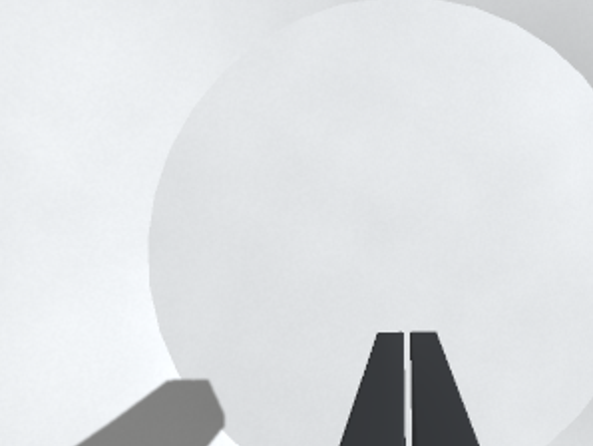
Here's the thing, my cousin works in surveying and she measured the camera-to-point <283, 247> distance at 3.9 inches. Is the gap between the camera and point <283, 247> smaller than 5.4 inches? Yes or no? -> Yes
